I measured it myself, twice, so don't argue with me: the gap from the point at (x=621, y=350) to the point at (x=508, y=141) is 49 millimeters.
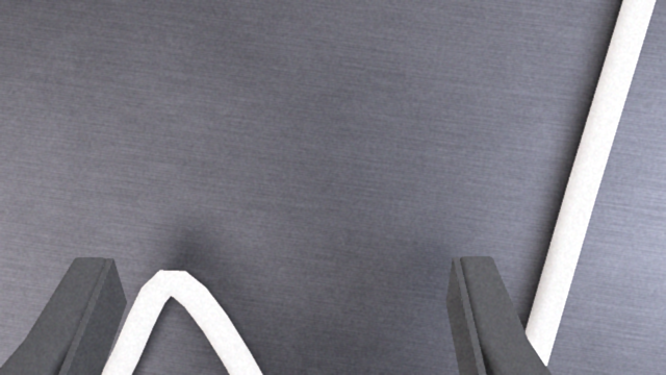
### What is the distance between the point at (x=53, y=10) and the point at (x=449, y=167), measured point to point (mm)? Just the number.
89

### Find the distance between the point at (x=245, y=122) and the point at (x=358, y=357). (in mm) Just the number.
55

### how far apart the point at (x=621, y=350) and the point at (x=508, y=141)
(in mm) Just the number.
49

